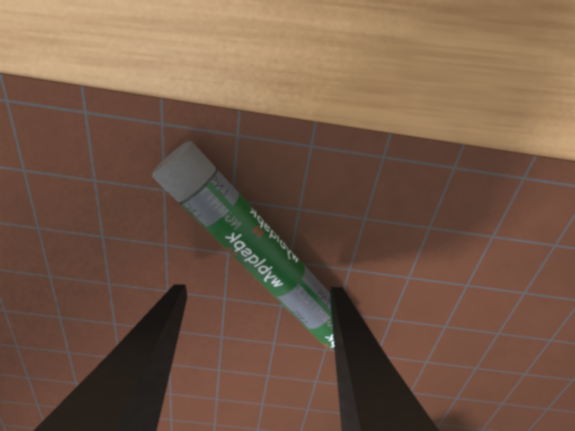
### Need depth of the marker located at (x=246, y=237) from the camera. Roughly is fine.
5 in

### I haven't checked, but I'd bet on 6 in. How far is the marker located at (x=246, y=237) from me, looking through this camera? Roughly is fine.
5 in

